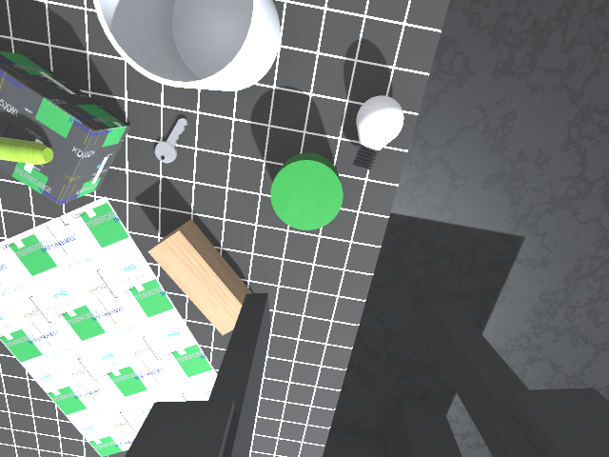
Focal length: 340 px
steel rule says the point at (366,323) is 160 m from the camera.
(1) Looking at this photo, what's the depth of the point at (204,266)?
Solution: approximately 0.307 m
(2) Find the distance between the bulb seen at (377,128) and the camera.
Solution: approximately 0.254 m
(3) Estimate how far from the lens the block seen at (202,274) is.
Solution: approximately 0.31 m
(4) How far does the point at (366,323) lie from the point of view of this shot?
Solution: About 1.323 m, going by the photo. Is 160 m a typo?
